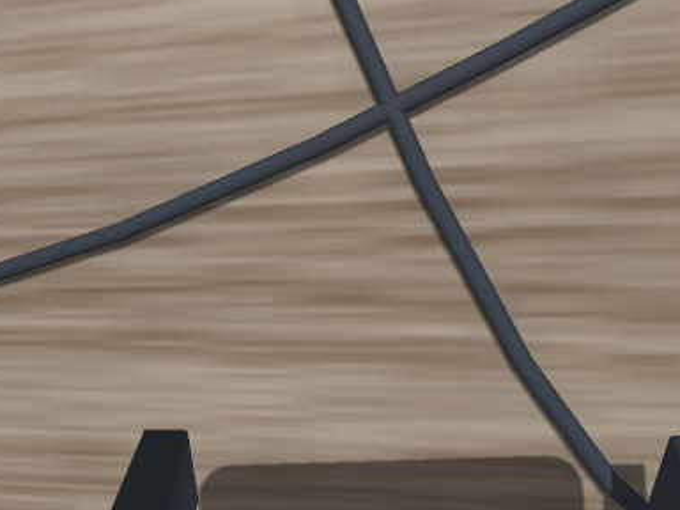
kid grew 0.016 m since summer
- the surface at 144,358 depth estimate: 0.14 m.
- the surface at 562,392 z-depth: 0.12 m.
